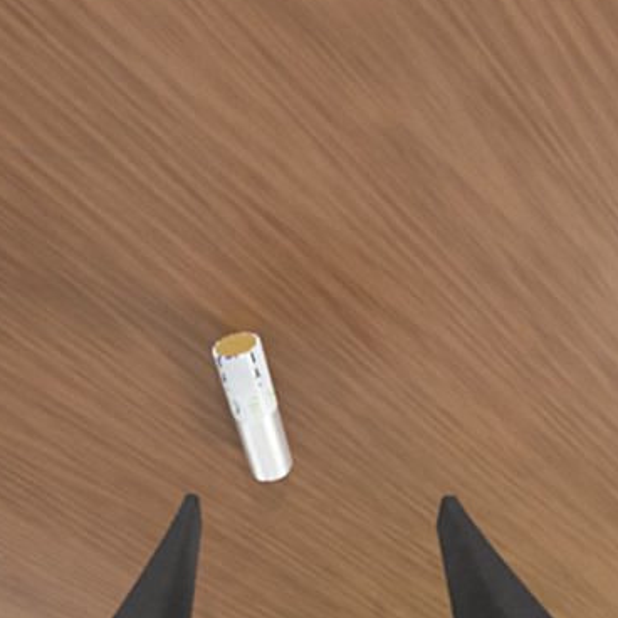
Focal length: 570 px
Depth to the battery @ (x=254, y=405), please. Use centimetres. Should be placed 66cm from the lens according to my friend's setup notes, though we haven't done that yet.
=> 17cm.
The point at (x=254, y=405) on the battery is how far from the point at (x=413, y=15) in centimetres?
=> 11cm.
